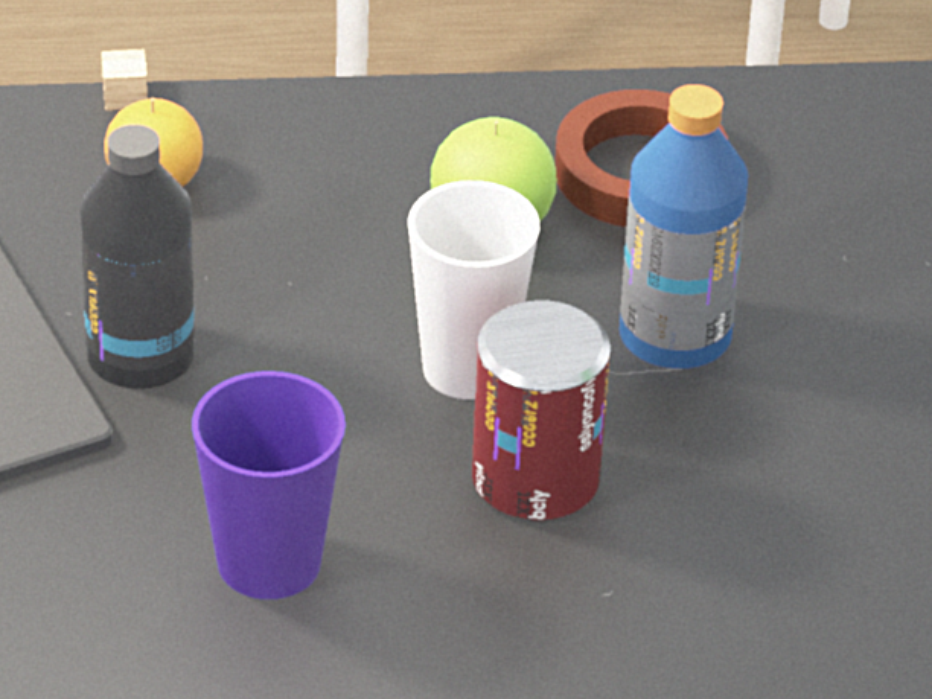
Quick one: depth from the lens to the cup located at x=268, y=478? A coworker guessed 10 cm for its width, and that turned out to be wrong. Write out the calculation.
True size ~ 7.2 cm
Edge pixels: (202, 474), (331, 495)
Size in pixels = sqrt((331 - 202)**2 + (495 - 474)**2) = 131 px
Focal length ~ 3890 px
Distance from the camera = focal length * true size / size in pixels = 3890 * 7.2 / 131 = 213.8 cm
